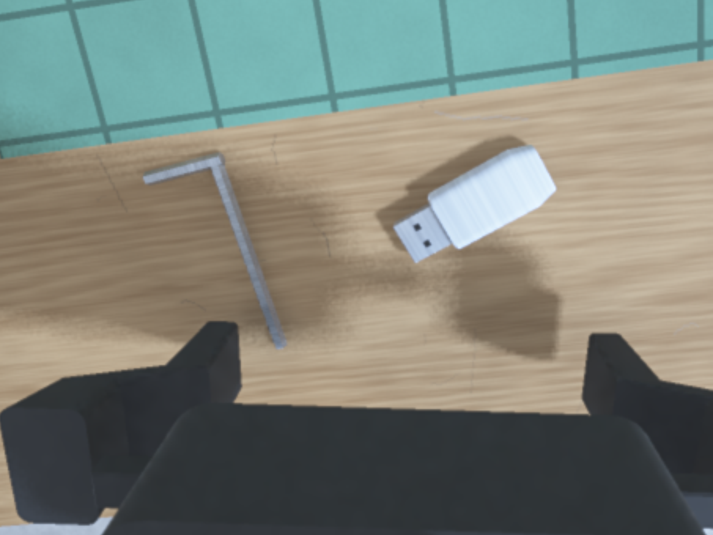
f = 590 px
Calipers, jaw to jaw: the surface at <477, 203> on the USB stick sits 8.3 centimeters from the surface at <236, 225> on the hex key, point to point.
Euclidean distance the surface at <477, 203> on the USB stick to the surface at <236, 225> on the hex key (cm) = 8.3
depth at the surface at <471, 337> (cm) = 21.6
